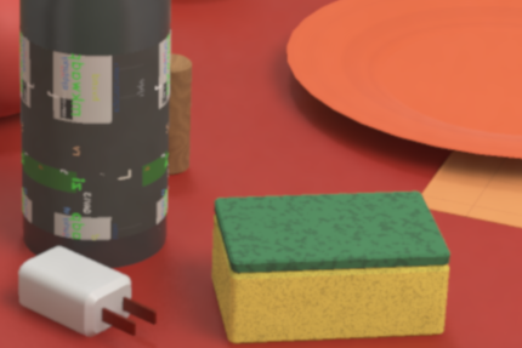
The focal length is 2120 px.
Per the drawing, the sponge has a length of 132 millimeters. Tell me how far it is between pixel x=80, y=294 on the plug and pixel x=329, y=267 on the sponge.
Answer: 134 millimeters
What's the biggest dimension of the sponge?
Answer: 132 millimeters
